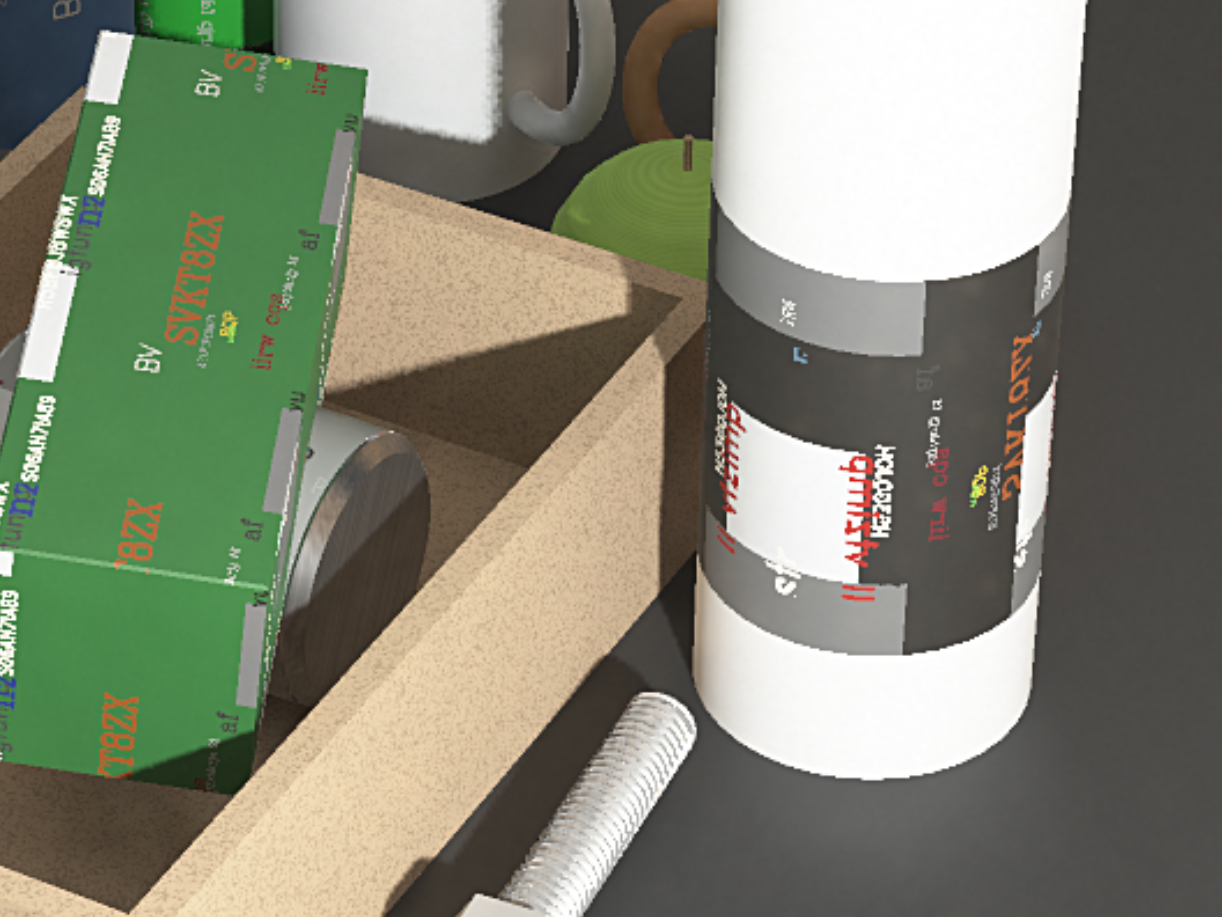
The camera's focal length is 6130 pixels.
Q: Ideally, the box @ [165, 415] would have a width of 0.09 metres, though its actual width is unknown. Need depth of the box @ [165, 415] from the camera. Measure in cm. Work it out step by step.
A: Physical size ≈ 7.3 cm
Endpoints: (16, 384), (309, 439)
Size in the image = √((309 - 16)² + (439 - 384)²) = 298 px
Depth = focal length · physical size / size in the image = 6130 · 7.3 / 298 = 150.2 cm
